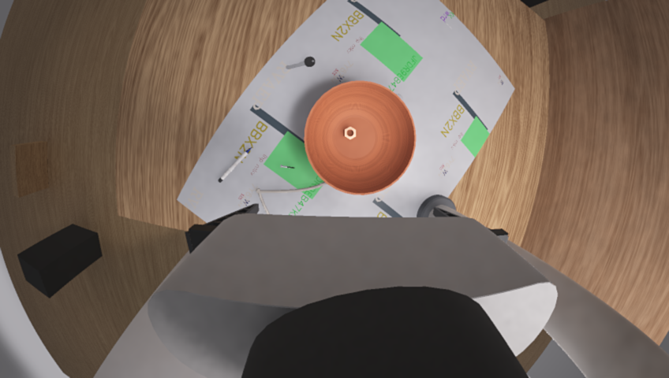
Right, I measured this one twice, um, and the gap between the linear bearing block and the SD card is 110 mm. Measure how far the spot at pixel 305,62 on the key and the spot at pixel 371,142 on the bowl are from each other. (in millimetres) 183 mm
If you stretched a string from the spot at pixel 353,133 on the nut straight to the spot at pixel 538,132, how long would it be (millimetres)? 531 mm
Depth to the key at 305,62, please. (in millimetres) 369 mm
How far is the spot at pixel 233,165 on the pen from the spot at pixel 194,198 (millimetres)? 106 mm
